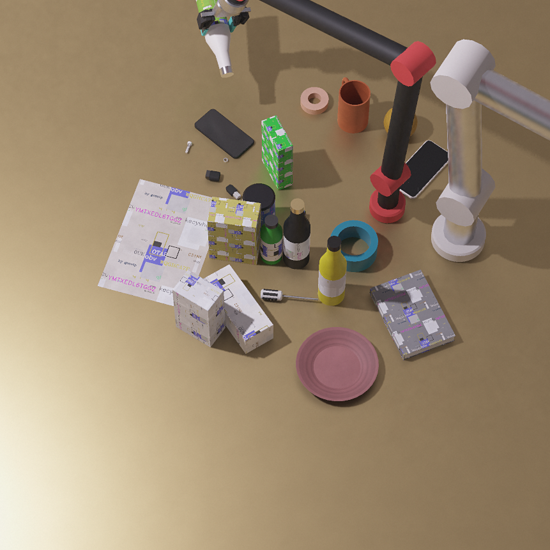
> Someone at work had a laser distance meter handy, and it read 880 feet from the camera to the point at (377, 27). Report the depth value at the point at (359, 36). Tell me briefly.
The depth is 12 feet.
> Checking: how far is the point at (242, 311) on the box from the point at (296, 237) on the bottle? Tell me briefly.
Straight line: 0.7 feet.
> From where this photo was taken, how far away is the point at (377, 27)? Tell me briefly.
880 feet can't be right. It looks like about 14.3 feet.
